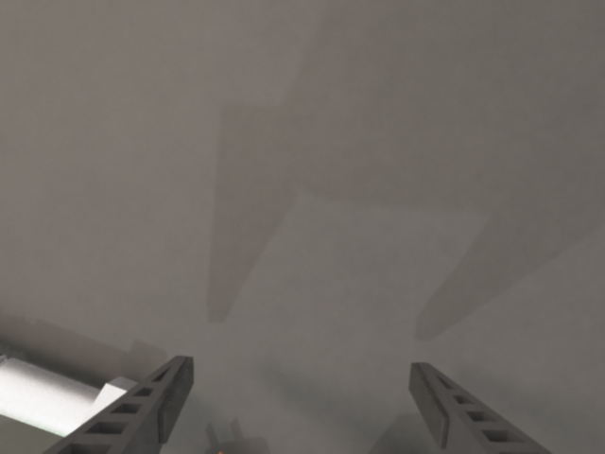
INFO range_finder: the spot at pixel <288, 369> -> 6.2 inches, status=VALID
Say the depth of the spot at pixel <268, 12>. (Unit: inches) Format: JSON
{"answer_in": 4.8}
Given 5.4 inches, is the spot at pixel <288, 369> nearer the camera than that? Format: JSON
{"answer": false}
